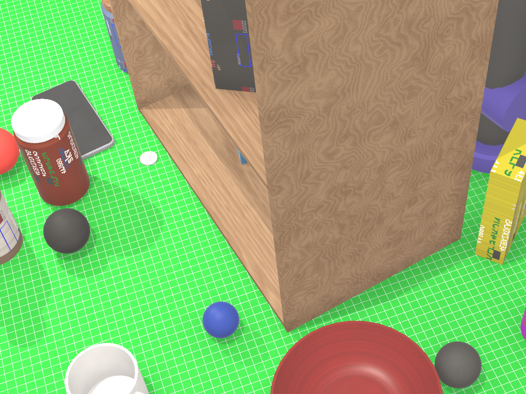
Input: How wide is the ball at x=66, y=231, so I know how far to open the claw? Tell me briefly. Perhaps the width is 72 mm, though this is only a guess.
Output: Roughly 56 mm.
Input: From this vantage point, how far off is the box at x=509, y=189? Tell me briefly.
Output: Roughly 1030 mm.
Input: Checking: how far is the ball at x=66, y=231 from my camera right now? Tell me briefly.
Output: Somewhere near 1134 mm.
